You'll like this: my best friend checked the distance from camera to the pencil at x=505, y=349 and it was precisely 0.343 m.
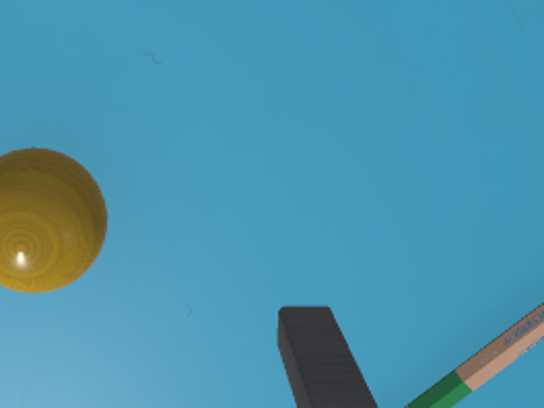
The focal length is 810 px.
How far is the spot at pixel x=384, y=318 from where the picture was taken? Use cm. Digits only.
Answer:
34.6
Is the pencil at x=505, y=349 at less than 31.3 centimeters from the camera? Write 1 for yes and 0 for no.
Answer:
0
